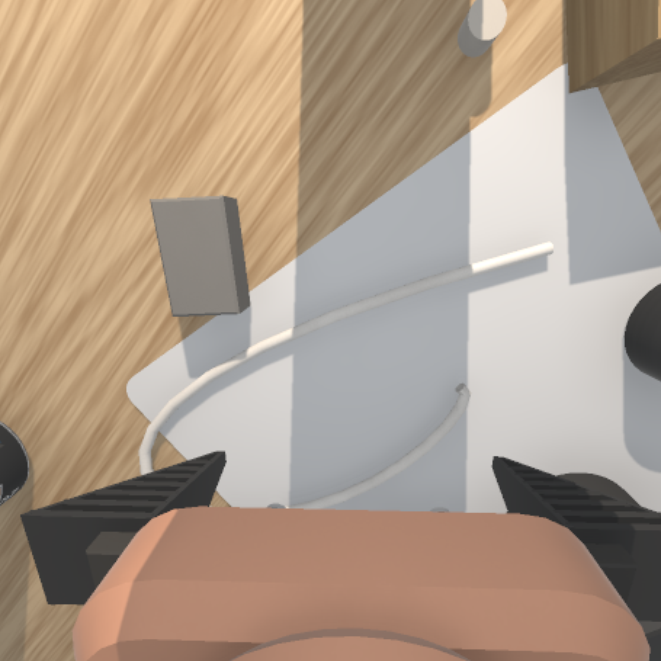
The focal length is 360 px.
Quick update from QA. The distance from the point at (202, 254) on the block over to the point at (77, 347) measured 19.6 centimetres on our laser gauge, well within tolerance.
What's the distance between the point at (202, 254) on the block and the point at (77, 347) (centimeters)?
From what you told me, 19.6 centimetres.
